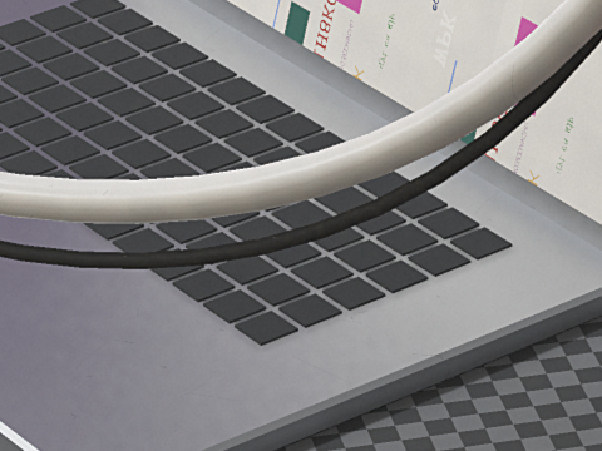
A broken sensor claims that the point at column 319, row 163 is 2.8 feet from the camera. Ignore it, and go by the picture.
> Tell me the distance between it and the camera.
4.2 feet
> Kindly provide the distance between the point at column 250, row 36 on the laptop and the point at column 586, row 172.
0.7 feet
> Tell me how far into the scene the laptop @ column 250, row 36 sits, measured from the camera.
5.8 feet
